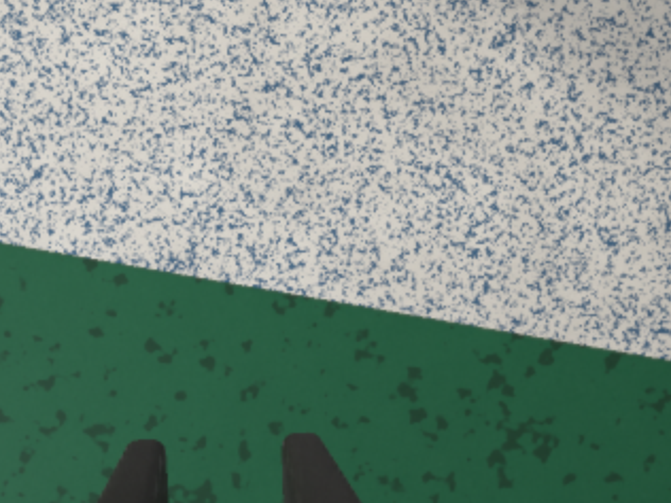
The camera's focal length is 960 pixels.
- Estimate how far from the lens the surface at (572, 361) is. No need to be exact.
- About 0.41 metres.
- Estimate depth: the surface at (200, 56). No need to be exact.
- Estimated at 0.37 metres.
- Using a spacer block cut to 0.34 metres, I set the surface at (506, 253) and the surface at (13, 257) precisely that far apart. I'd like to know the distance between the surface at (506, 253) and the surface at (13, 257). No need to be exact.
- It comes to 0.34 metres.
